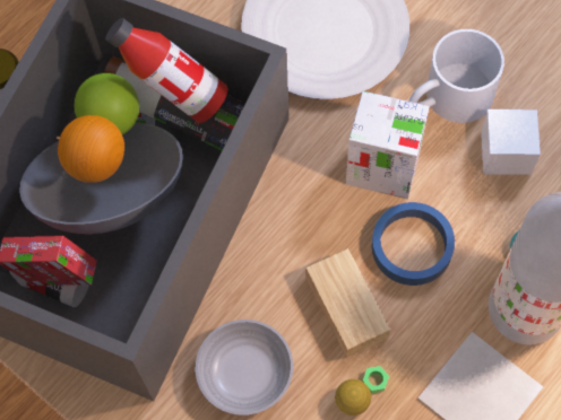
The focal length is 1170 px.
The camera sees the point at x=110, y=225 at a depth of 123.9 cm.
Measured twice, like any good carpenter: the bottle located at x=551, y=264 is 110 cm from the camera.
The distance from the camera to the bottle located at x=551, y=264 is 110 cm.
